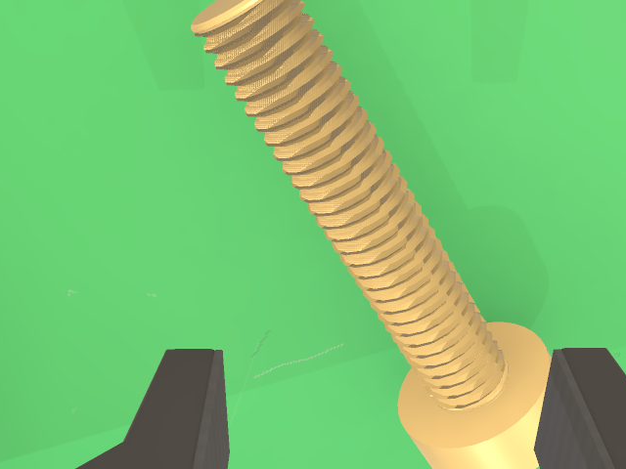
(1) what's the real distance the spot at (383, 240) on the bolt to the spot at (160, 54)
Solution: 47 mm.
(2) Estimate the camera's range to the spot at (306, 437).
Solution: 166 mm.
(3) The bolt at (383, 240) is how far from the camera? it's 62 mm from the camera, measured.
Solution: 62 mm.
